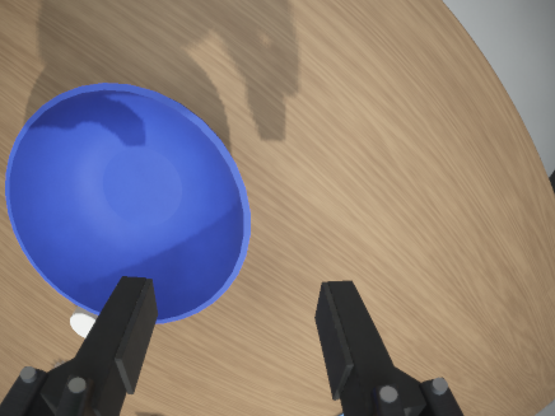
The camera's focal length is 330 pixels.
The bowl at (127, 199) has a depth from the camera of 0.182 meters.
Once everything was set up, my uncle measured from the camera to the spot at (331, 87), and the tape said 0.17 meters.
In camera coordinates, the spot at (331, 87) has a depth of 0.17 meters.
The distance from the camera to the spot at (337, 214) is 0.202 meters.
